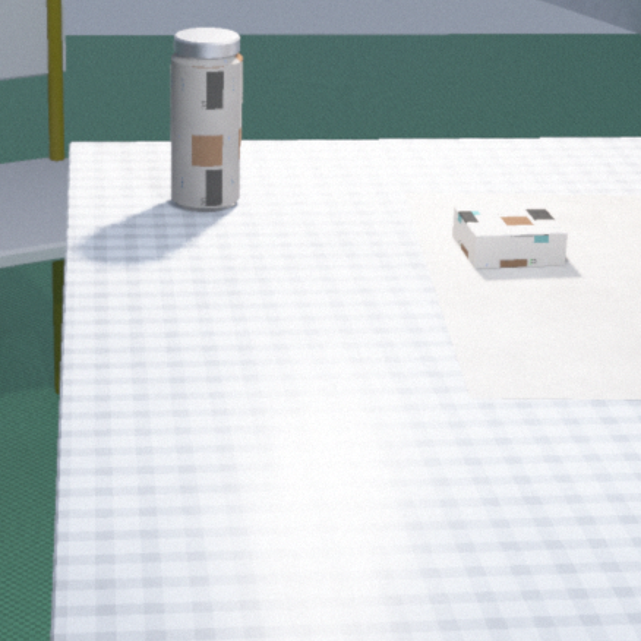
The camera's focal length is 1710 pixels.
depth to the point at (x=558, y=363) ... 122 cm.
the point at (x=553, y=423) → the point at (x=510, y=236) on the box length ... 28 cm.
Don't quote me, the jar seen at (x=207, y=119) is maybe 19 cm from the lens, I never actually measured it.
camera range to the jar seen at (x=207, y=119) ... 145 cm.
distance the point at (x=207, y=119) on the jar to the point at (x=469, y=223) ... 24 cm.
